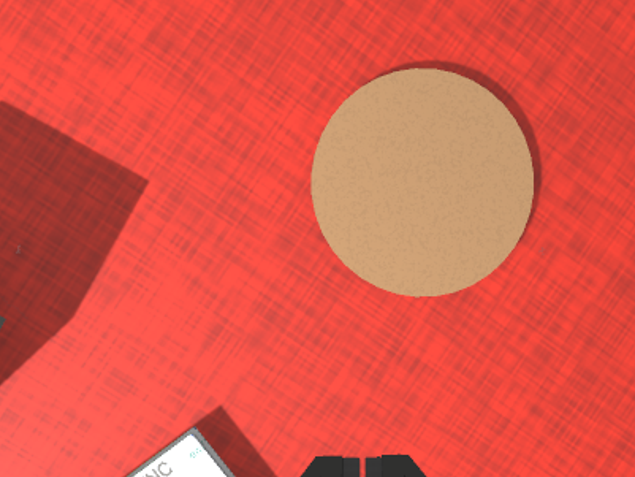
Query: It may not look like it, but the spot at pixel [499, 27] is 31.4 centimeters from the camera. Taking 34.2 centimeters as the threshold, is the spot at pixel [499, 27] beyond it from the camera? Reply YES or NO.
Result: NO
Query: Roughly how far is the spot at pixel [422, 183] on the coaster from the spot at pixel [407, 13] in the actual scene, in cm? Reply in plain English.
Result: It comes to 7.7 centimeters.
